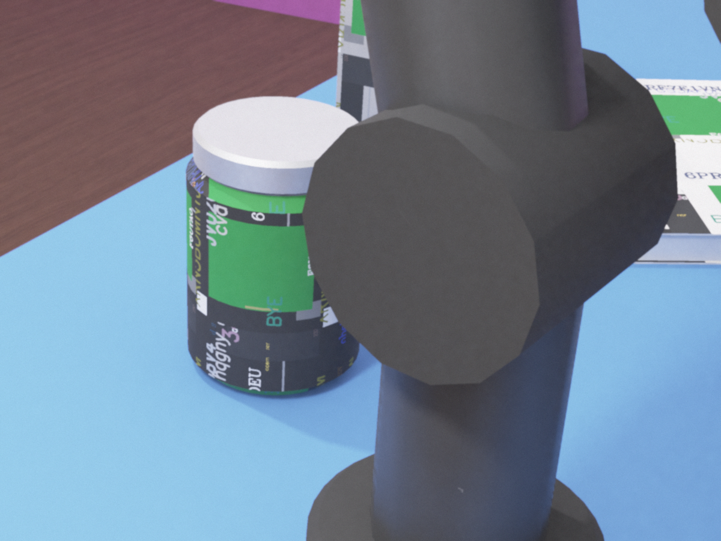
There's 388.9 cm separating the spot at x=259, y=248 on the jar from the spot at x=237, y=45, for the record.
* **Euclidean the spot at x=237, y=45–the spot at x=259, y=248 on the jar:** 388.9 cm
